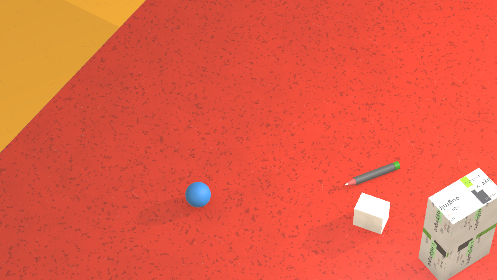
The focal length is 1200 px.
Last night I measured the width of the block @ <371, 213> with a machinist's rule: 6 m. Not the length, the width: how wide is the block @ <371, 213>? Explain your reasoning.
6 m can't be right, so I'll go by the picture.
Distance from the camera ≈ 196.1 cm
Edges: (355, 207), (387, 219)
Size in the image = √((387 − 355)² + (219 − 207)²) = 34 px
Physical size = distance from the camera × size in the image / focal length = 196.1 × 34 / 1200 = 5.6 cm
